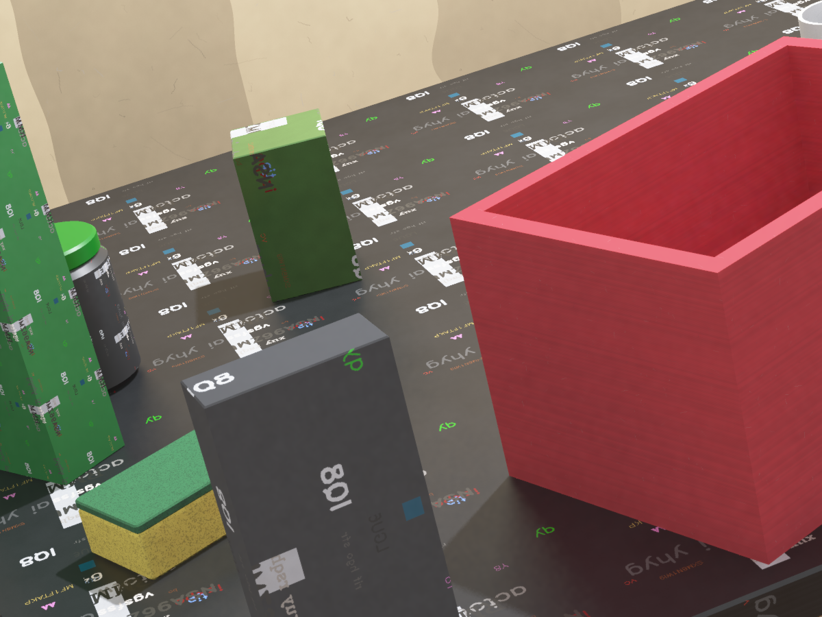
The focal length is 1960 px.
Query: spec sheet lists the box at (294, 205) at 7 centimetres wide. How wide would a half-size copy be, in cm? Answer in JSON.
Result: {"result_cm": 3.5}
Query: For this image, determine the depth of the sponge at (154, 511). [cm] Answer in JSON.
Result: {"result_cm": 114.3}
